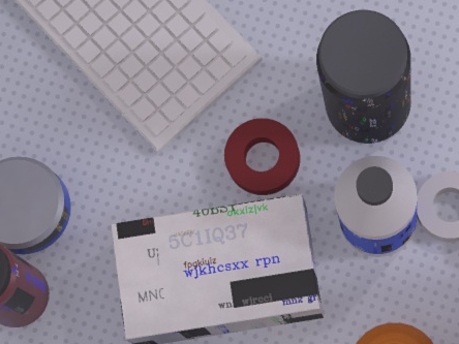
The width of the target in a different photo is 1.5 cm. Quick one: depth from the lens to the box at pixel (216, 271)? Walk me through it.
Actual size: about 11.0 cm
Edges: (205, 208), (225, 333)
Apparent size = sqrt((225 - 205)^2 + (333 - 208)^2) = 127 px
Focal length: about 1460 px
Distance = focal length * actual size / apparent size = 1460 * 11.0 / 127 = 126.5 cm
